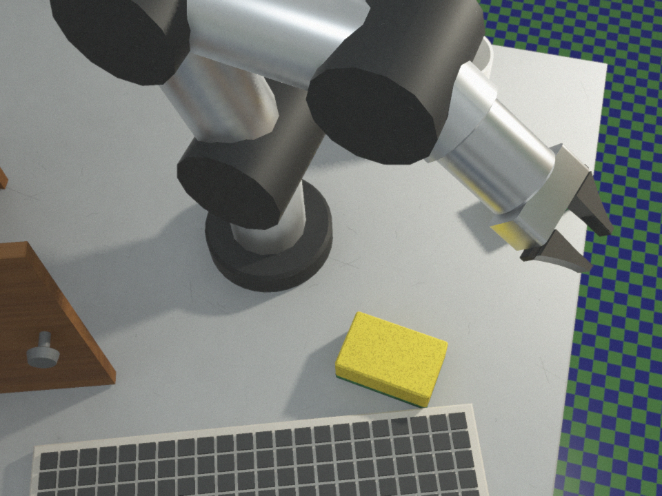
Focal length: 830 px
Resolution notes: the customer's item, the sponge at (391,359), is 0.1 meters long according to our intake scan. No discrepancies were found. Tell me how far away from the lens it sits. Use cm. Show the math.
Real size = 10.0 cm (from the question)
Opposite edges: (343, 343), (438, 376)
Size in the image = √((438 − 343)² + (376 − 343)²) = 101 px
Depth = focal length × real size ÷ size in the image = 830 × 10.0 ÷ 101 = 82.2 cm
